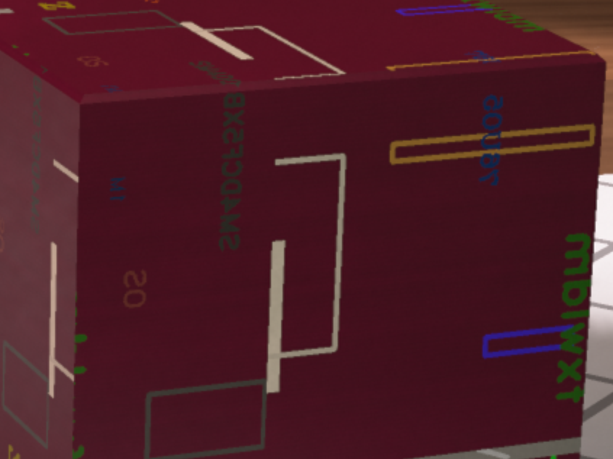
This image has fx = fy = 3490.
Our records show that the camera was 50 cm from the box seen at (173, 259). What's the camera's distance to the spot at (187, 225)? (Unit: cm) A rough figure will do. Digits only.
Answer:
50
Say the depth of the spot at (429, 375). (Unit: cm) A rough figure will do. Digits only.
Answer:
52
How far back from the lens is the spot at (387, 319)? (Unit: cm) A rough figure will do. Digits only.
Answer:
52
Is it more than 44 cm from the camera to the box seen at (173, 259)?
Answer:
Yes
